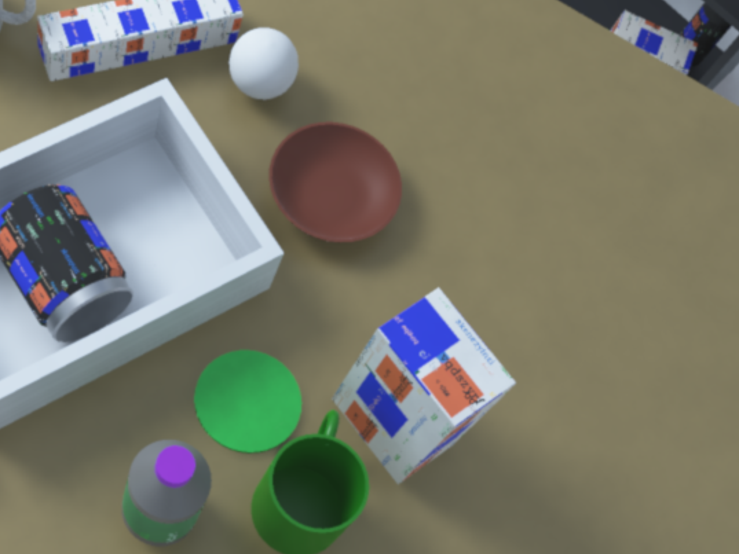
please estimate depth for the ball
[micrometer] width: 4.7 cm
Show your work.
Real span ~ 4.7 cm (your figure)
Edge pixels: (239, 87), (288, 39)
Span in the image = sqrt((288 - 239)**2 + (87 - 39)**2) = 69 px
Focal length ~ 1260 px
Distance from the camera = focal length * real span / span in the image = 1260 * 4.7 / 69 = 85.8 cm
